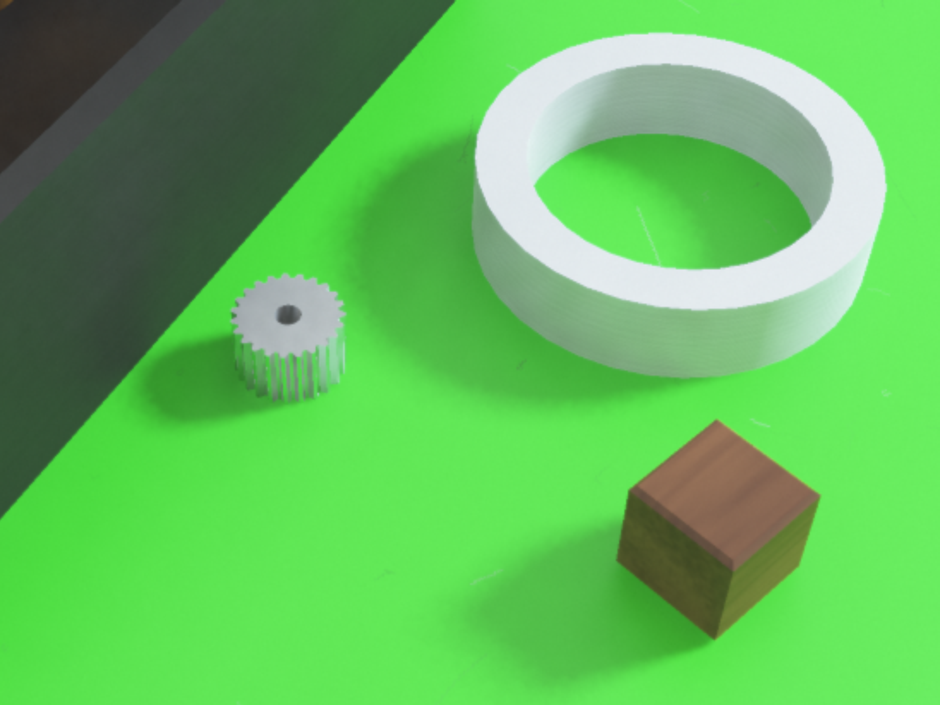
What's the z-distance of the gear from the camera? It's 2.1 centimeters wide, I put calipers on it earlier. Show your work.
Actual size = 2.1 cm (from the question)
Endpoints: (234, 345), (345, 332)
Size in the image = sqrt((345 - 234)**2 + (345 - 332)**2) = 112 px
Focal length ~ 1750 px
Distance = focal length * actual size / size in the image = 1750 * 2.1 / 112 = 32.8 cm
